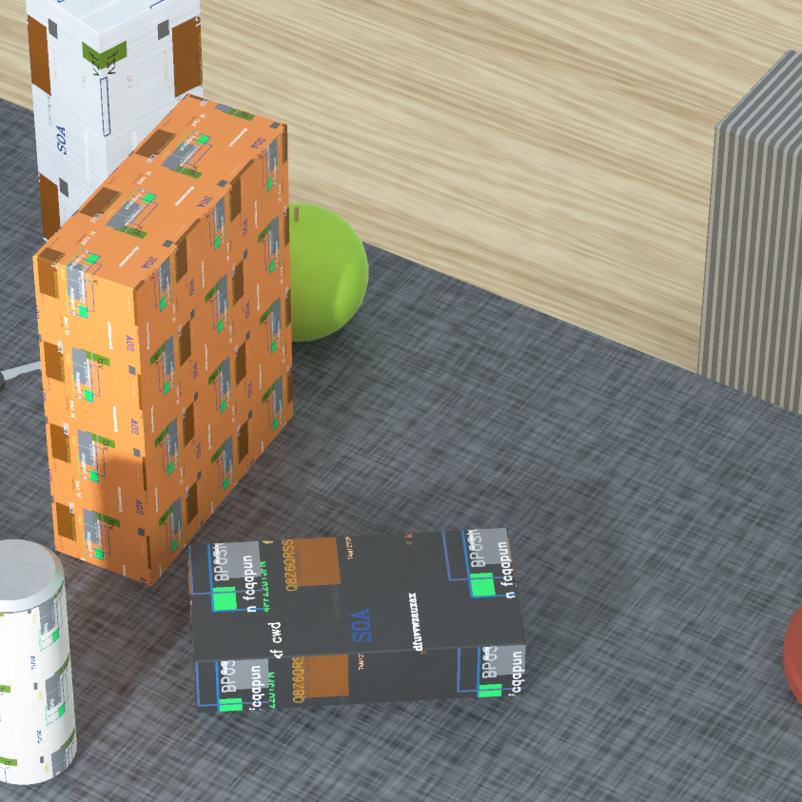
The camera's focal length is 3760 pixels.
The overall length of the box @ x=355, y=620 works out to 17 cm.
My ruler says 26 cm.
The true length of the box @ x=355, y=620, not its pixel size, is 26 cm.
